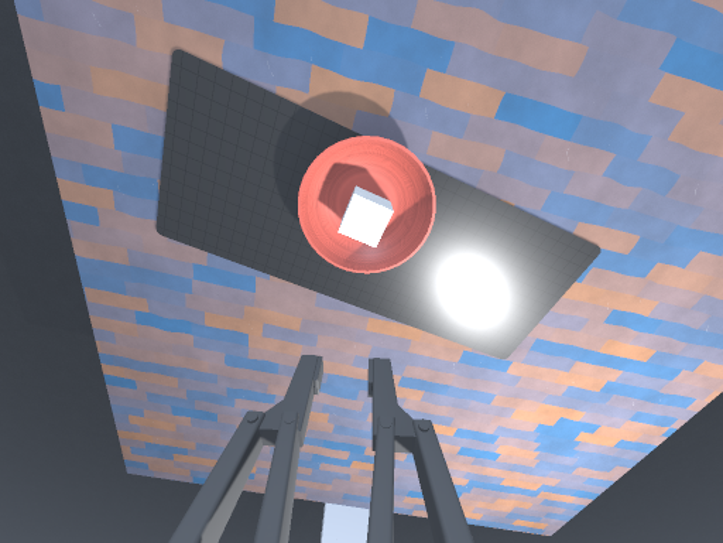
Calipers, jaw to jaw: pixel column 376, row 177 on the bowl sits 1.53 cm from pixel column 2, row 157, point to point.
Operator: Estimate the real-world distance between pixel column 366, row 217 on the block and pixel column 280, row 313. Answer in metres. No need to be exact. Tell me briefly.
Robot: The distance is about 0.21 m.
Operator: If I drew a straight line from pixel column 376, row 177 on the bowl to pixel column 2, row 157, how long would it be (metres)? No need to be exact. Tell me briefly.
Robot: That 1.53 cm doesn't fit this picture. I'd estimate 1.53 m.
